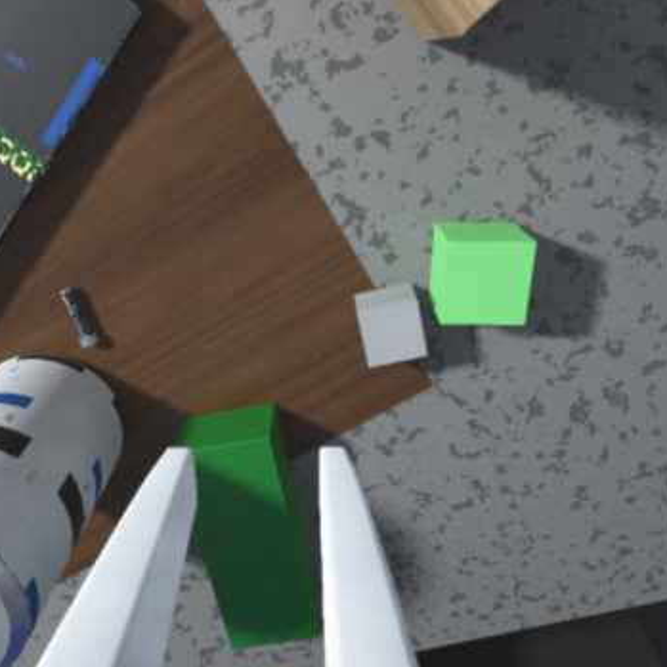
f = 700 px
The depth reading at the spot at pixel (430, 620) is 35cm.
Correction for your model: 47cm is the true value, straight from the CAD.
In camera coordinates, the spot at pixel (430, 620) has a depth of 47cm.
